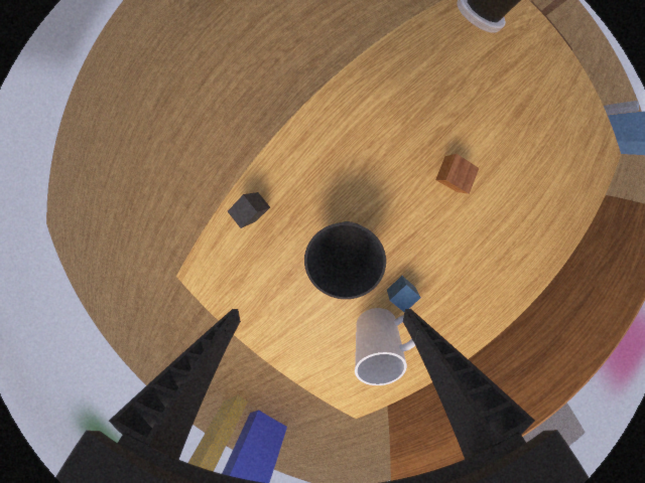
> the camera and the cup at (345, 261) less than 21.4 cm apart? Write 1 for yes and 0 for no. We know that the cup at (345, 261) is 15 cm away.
1
